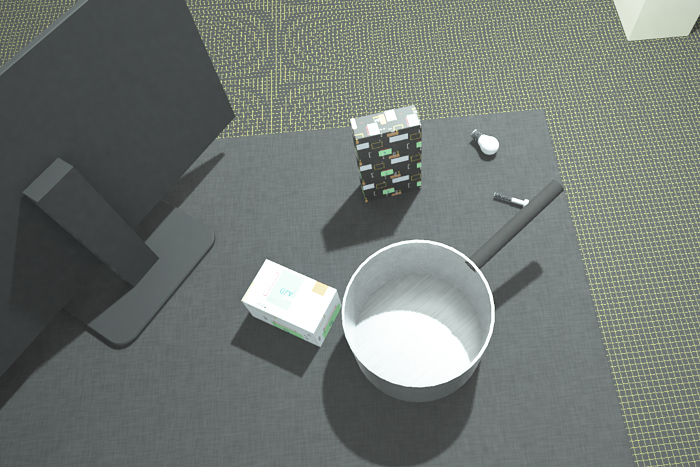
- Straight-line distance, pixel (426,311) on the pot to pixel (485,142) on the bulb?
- ~30.5 centimetres
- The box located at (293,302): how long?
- ~12.7 centimetres
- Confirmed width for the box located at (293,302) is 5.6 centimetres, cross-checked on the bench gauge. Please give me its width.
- 5.6 centimetres
